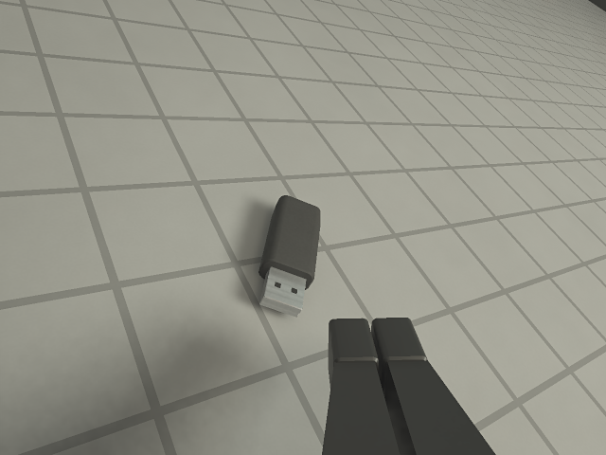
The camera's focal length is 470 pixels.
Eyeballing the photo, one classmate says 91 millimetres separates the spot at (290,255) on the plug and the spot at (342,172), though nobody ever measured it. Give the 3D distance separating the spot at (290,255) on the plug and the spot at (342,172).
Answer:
It's about 73 millimetres.
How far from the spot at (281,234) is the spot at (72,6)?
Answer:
About 154 millimetres, straight-line.
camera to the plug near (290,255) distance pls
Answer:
Maybe 145 millimetres.
